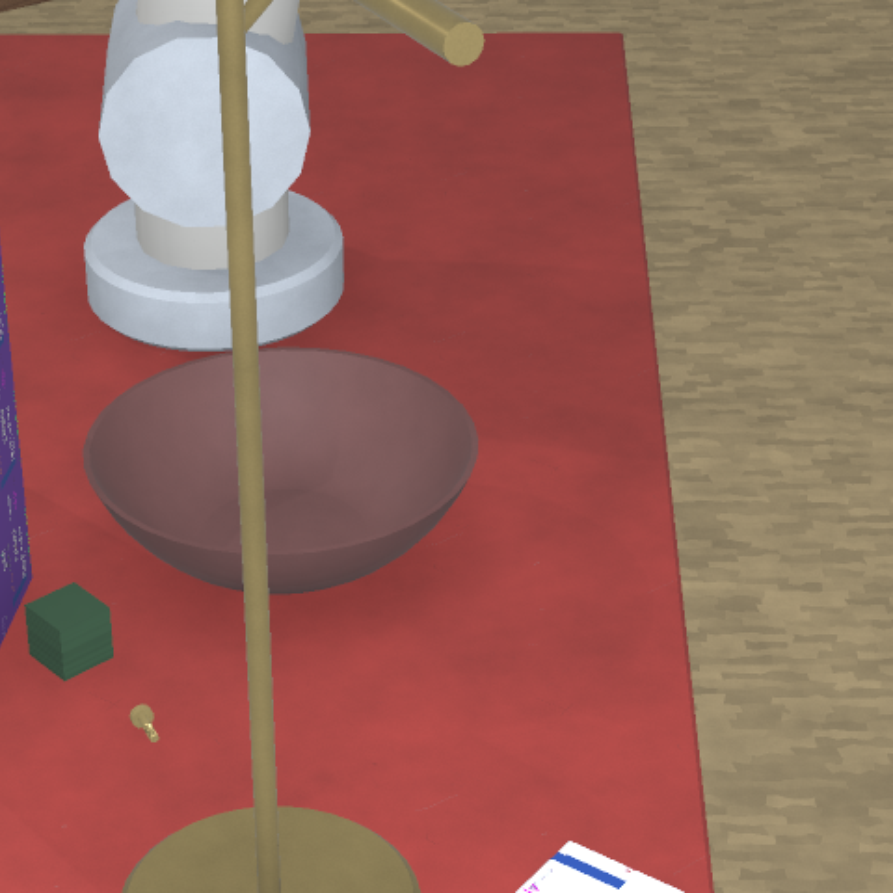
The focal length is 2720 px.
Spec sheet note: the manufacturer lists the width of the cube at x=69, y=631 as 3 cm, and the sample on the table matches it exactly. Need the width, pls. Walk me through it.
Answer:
Actual size = 3.0 cm (given)
There's nothing to calculate: the width is 3.0 cm.
